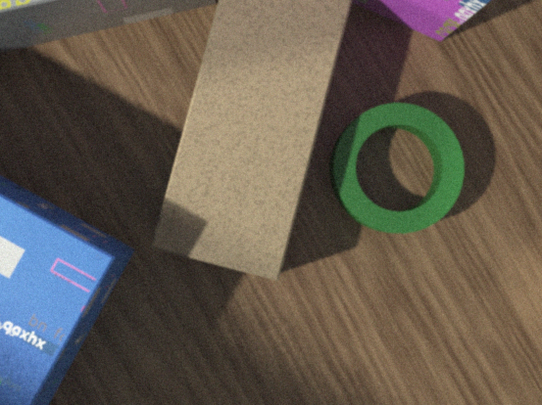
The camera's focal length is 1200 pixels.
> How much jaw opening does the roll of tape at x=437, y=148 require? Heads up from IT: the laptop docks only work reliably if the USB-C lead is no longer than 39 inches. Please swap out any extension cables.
1.9 inches.
